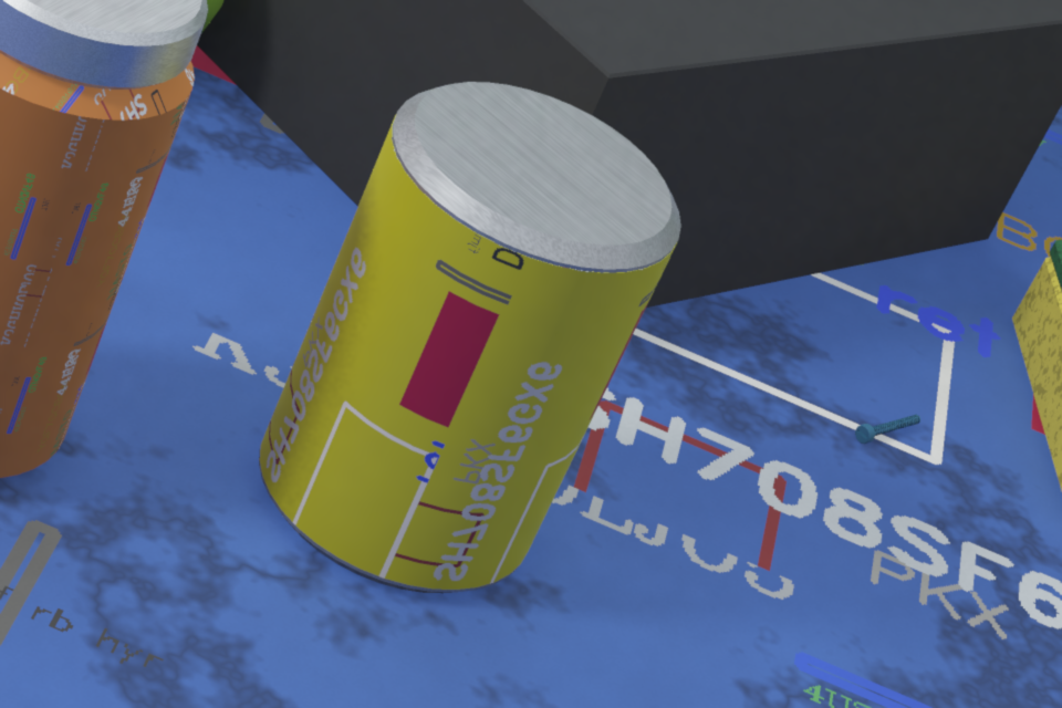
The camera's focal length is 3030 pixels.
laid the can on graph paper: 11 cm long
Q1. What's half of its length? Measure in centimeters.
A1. 5.5 cm

